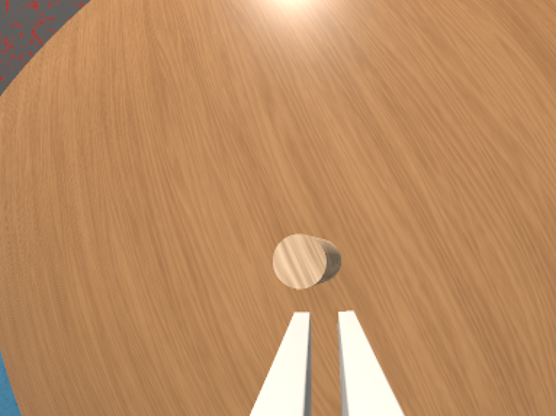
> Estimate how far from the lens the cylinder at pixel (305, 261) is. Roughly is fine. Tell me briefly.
The cylinder at pixel (305, 261) sits 16 centimeters from the camera.
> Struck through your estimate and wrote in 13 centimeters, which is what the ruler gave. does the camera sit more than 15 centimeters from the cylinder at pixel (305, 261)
no
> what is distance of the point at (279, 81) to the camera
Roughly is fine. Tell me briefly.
The distance between the lens and the point at (279, 81) is 19 centimeters.
